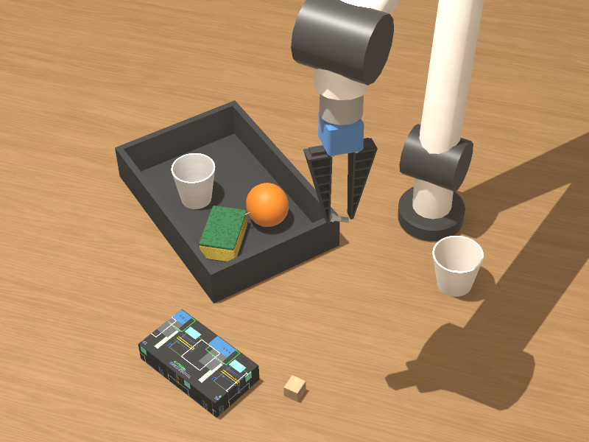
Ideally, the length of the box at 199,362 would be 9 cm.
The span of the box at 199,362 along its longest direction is 18 cm.
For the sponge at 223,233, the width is 7 cm.
